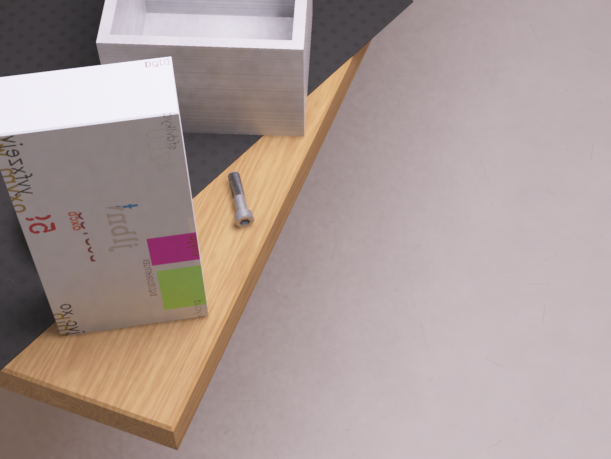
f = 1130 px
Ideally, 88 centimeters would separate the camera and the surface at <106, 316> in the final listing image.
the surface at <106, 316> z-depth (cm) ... 65.5
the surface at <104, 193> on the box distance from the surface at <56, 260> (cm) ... 6.2
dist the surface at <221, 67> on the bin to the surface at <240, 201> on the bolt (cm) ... 8.4
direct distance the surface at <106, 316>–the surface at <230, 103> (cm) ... 16.6
